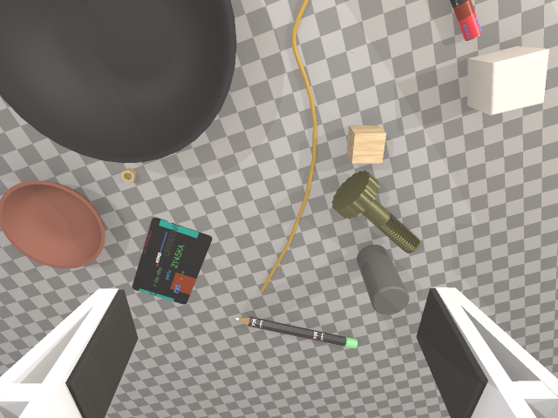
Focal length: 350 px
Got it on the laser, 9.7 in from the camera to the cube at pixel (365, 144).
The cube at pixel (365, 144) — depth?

9.7 in.

